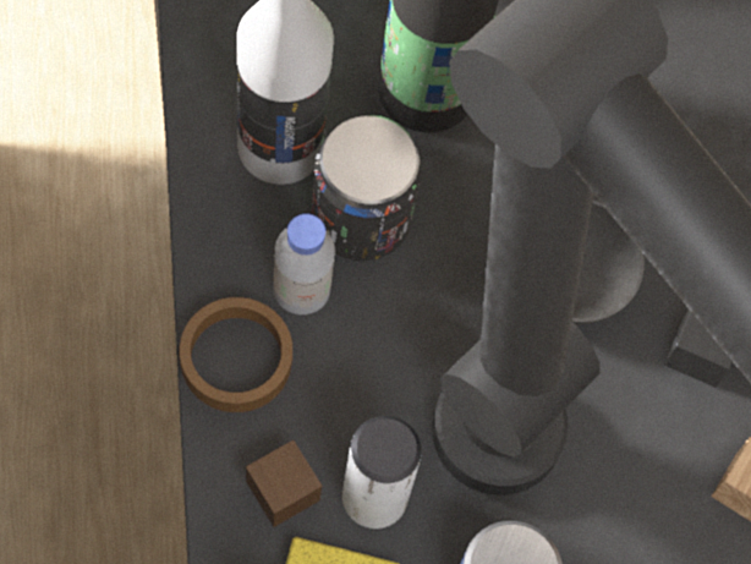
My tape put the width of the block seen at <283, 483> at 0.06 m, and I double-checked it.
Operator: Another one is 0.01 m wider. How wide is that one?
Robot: 0.07 m
